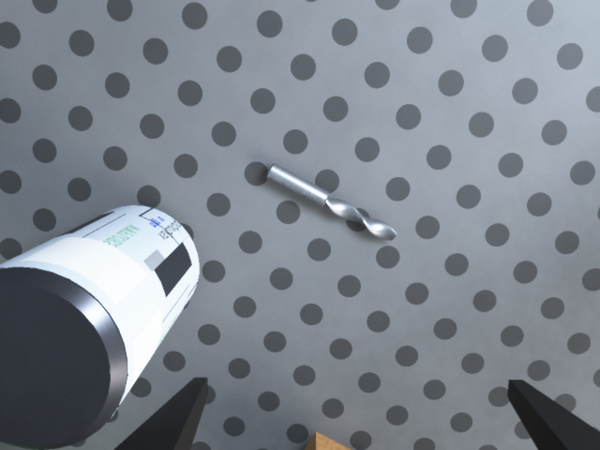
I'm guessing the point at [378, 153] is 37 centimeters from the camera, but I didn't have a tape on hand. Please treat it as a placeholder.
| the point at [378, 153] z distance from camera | 27.5 centimeters |
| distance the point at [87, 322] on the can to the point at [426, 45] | 20.2 centimeters |
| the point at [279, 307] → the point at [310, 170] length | 7.9 centimeters |
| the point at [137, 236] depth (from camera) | 23.1 centimeters |
